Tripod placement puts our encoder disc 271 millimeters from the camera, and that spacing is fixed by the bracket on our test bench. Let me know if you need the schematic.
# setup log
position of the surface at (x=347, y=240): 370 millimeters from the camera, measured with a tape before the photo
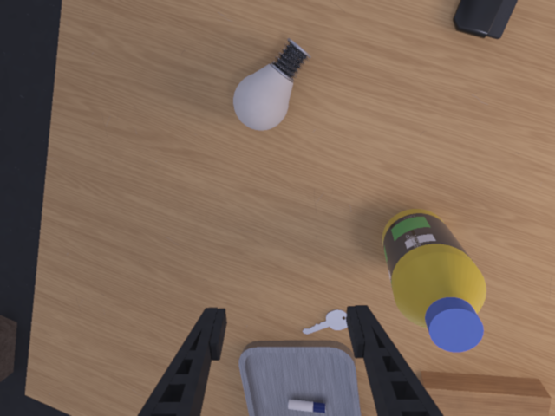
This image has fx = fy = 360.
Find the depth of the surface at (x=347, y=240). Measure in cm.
37 cm.
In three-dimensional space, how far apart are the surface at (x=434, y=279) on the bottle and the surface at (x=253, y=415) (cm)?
About 32.1 cm.
